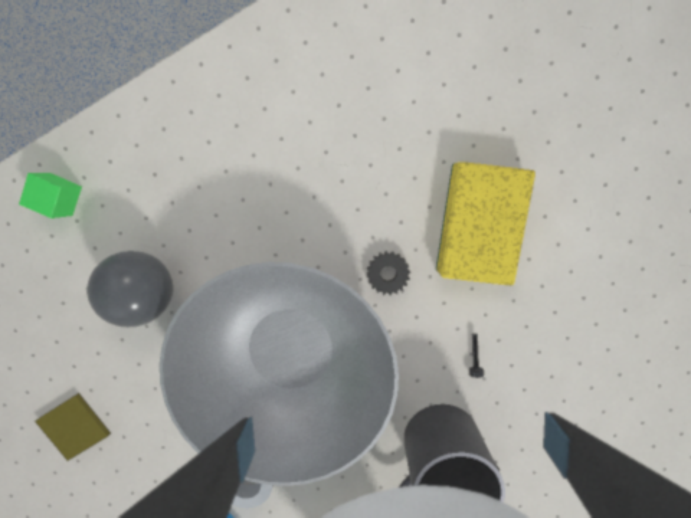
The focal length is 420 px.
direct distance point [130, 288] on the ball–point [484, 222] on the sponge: 29.4 cm.
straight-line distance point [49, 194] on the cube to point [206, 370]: 20.1 cm.
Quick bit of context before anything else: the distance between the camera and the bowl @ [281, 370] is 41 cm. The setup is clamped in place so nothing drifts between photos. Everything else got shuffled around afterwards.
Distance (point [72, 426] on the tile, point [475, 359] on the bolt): 40.3 cm.
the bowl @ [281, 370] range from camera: 41 cm.
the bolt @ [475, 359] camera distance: 39.6 cm.
